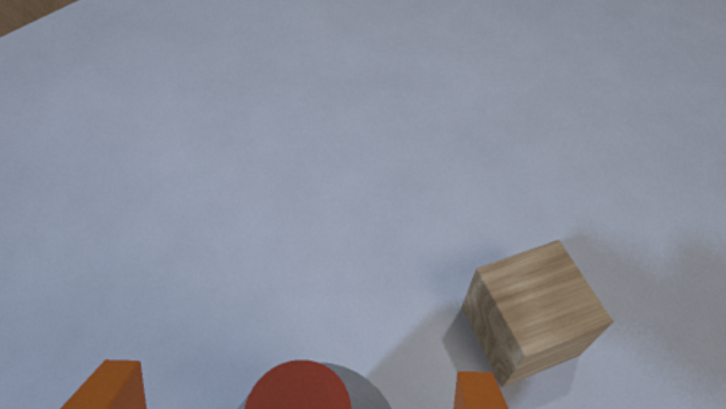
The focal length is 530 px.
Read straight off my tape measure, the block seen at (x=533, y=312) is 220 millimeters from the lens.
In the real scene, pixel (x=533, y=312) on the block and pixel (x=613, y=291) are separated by 79 millimeters, point to point.
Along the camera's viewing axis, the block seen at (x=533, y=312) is 220 millimeters out.
